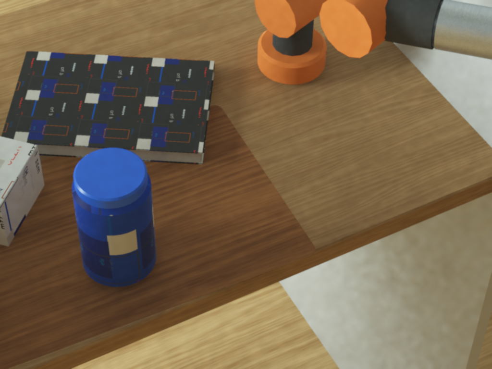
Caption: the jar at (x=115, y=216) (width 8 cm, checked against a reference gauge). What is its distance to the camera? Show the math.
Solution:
Real size ≈ 8.0 cm (as stated)
Endpoints: (76, 220), (153, 214)
Apparent size = √((153 − 76)² + (220 − 214)²) = 77 px
Focal length ≈ 1170 px
Depth = focal length × real size ÷ apparent size = 1170 × 8.0 ÷ 77 = 121.6 cm
